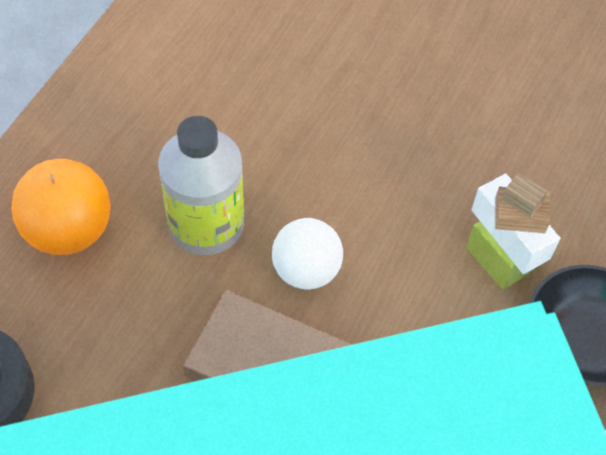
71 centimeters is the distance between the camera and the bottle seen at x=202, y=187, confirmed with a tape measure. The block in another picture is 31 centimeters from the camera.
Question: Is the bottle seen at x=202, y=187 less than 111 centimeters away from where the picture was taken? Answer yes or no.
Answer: yes

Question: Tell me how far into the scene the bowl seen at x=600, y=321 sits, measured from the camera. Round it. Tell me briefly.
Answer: That's 76 centimeters.

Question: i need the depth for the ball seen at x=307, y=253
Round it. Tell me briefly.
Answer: Depth: 73 centimeters.

